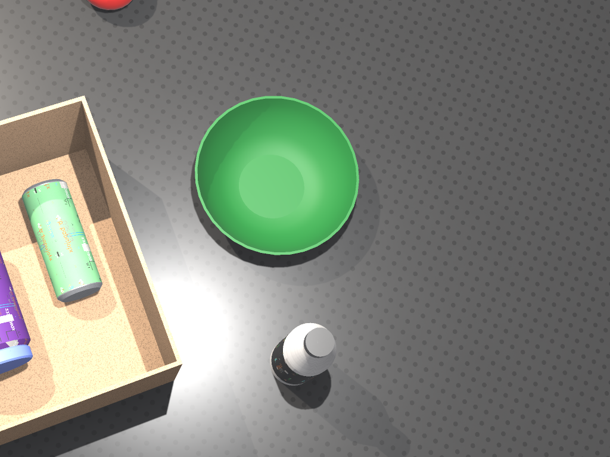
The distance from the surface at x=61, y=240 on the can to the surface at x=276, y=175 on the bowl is 27.5 cm.
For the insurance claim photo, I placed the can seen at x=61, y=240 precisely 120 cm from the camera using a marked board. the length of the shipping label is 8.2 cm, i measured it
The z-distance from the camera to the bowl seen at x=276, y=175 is 131.3 cm.
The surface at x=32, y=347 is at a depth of 121.9 cm.
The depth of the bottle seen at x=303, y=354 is 111.8 cm.
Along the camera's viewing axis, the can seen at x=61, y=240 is 120 cm out.
